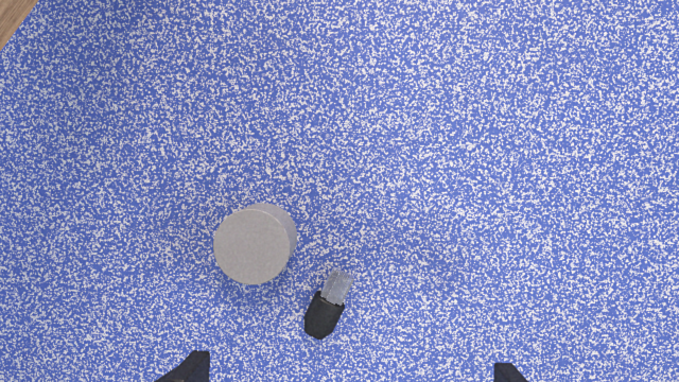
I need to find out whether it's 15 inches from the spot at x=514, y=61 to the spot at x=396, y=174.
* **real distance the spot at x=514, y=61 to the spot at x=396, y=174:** 3.2 inches.
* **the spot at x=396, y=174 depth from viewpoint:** 7.7 inches.
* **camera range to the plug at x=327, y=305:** 7.4 inches.
